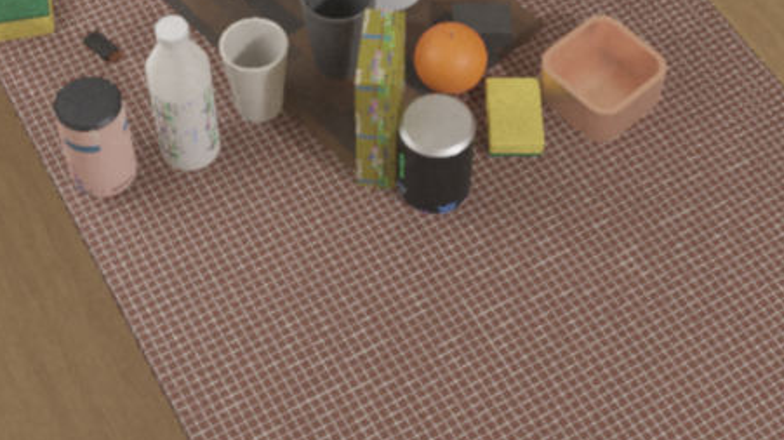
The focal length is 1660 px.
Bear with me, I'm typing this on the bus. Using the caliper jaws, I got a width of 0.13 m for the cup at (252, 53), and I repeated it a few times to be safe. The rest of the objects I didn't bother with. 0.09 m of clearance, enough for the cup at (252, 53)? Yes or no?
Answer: No.
